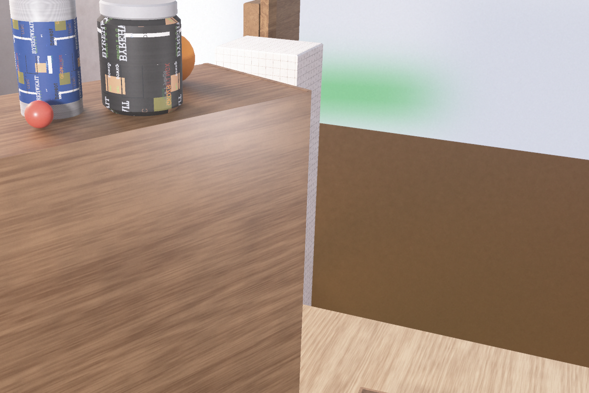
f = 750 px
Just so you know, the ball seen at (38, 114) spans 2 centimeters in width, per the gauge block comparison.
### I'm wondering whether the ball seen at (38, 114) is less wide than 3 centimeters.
Yes.

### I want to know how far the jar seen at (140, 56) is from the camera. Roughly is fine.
Around 57 centimeters.

